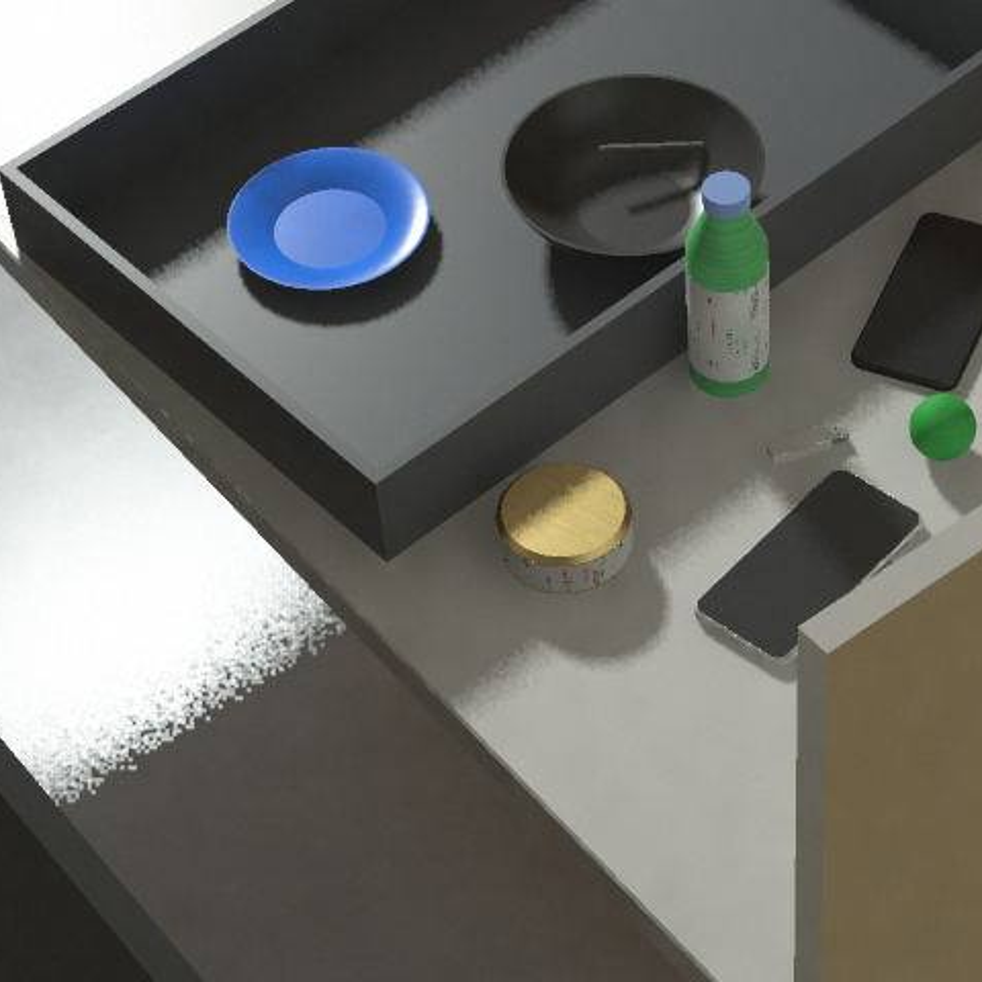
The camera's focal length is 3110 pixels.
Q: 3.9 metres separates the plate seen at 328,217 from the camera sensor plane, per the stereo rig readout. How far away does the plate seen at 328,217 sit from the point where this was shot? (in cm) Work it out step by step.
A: Depth = 390.0 cm, as given
No estimate is needed, so the answer is 390.0 cm.
